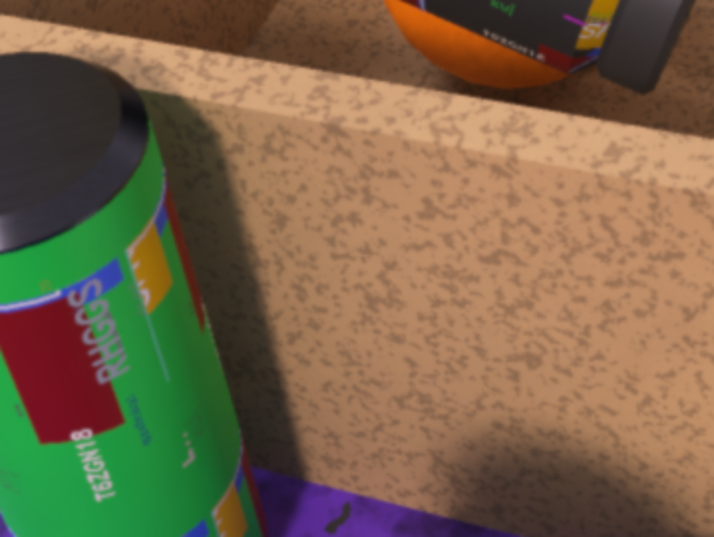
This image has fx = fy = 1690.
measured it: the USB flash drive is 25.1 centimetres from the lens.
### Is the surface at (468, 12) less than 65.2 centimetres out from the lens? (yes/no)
yes

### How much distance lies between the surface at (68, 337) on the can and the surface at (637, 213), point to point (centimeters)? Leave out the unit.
10.4

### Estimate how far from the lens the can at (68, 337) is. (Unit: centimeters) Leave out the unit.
30.6

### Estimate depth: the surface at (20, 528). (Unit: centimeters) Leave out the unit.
35.4

